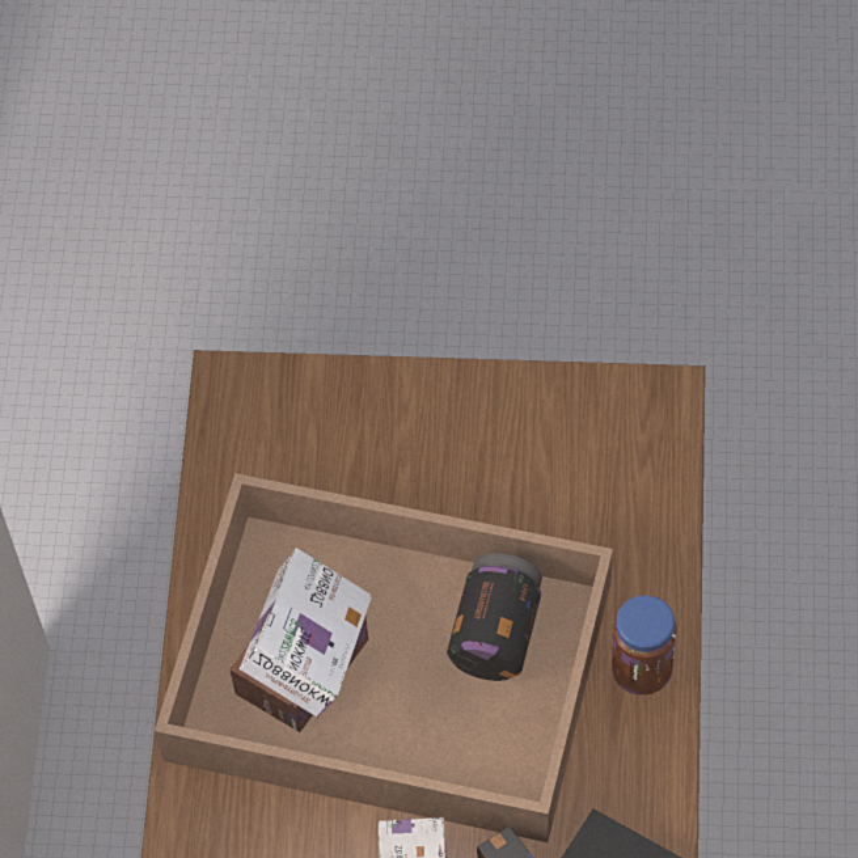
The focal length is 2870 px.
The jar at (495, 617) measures 0.08 meters across.
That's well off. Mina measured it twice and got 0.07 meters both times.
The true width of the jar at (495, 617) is 0.07 meters.
